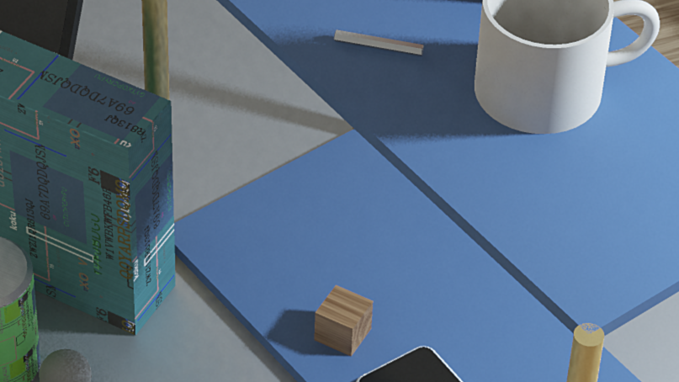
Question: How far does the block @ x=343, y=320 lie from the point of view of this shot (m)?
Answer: 1.91 meters.

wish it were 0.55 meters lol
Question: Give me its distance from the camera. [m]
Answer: 1.91 meters.

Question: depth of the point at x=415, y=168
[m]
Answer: 1.63 meters.

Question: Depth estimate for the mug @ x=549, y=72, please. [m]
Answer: 1.62 meters.

